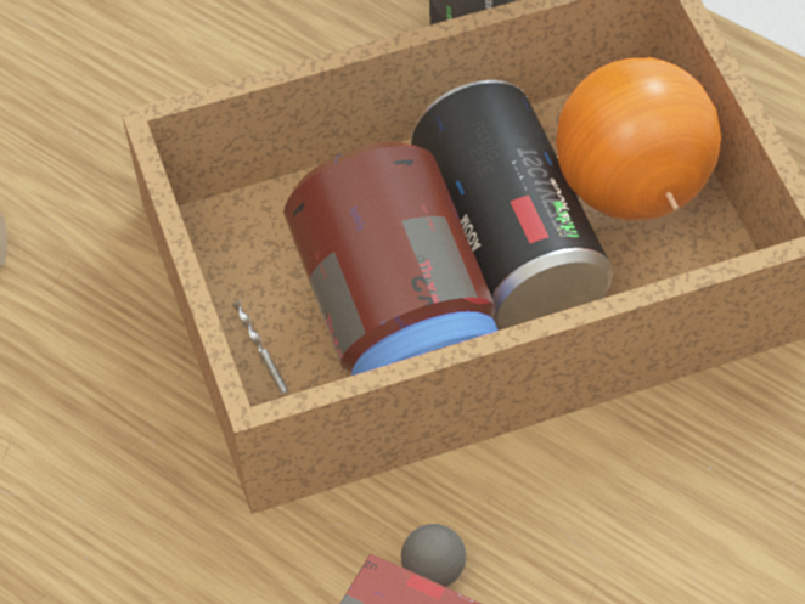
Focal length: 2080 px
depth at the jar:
96 cm.
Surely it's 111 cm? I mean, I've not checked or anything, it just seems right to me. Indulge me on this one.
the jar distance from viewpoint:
96 cm.
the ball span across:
3 cm.
